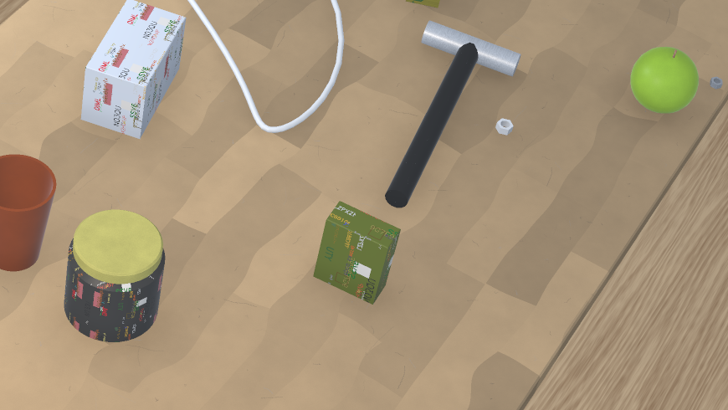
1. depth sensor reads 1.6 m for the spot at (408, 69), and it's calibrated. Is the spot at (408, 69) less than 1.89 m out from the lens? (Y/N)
Y
